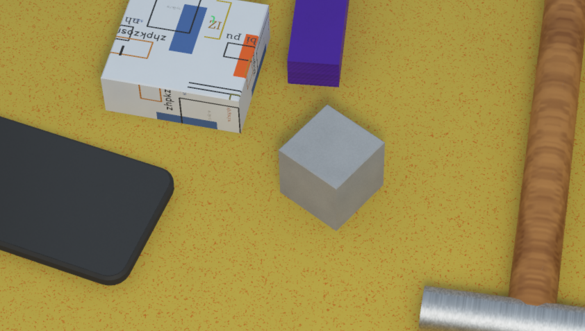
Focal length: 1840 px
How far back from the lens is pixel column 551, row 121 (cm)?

99.5 cm.

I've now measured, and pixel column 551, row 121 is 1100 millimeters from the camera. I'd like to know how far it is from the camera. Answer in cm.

110 cm.

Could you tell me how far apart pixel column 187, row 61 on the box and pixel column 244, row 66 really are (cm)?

3.5 cm.

